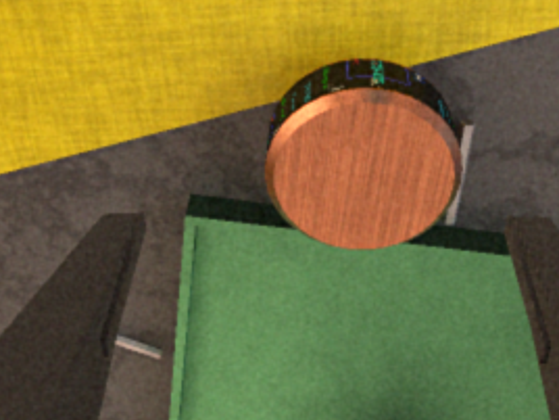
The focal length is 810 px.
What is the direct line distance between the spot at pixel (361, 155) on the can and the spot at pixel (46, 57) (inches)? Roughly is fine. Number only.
6
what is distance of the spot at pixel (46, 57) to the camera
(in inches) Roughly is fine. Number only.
14
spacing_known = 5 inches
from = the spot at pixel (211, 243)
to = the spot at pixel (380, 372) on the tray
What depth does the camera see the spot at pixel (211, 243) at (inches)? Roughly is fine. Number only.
16
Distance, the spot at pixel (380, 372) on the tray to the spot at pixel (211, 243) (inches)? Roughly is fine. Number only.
5
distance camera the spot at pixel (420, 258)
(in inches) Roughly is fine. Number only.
16
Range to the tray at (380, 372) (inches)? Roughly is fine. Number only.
18
